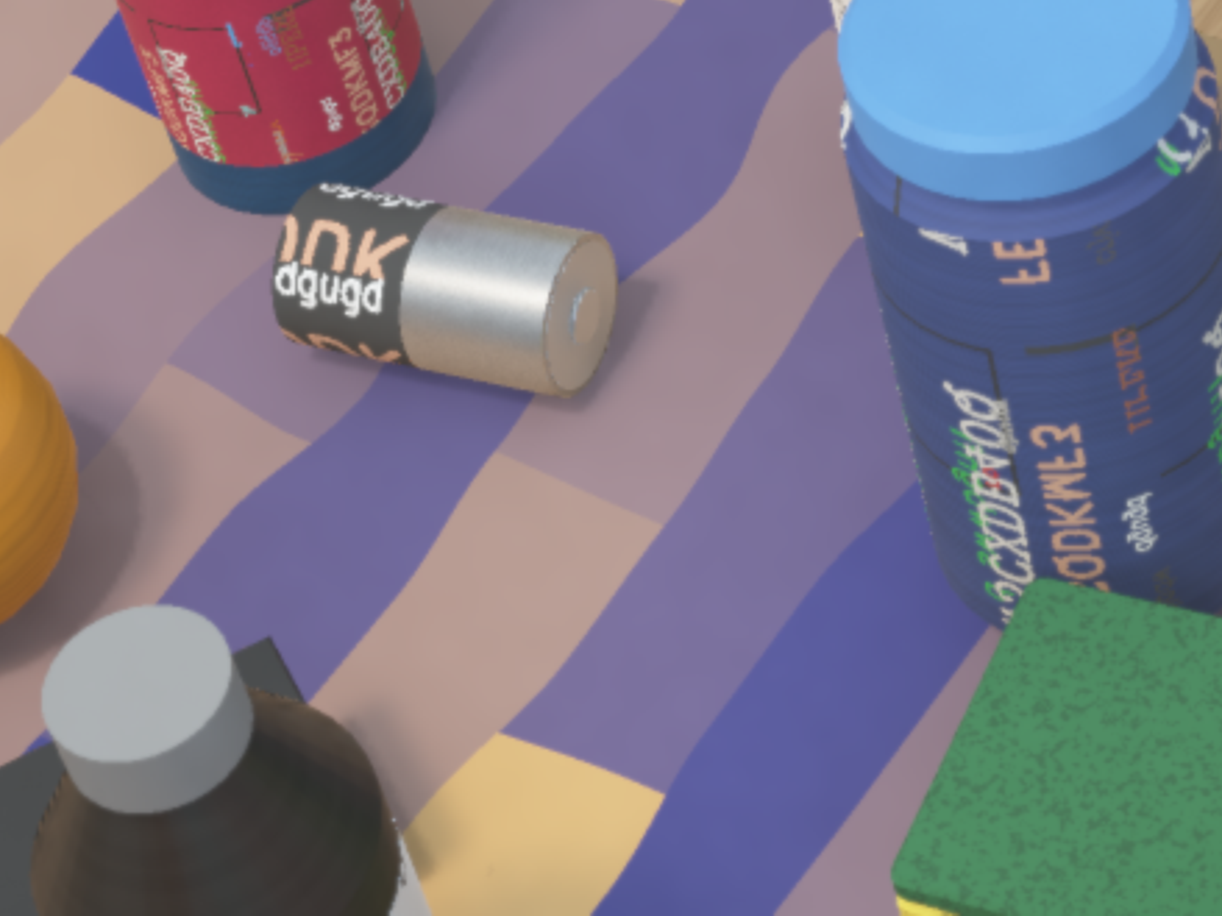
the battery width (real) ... 3.2 cm.
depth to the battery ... 85.6 cm.
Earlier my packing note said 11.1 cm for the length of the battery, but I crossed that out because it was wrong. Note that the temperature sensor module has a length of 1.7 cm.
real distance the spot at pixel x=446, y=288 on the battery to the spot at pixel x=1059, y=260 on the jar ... 17.1 cm.
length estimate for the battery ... 6.8 cm.
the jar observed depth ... 71.6 cm.
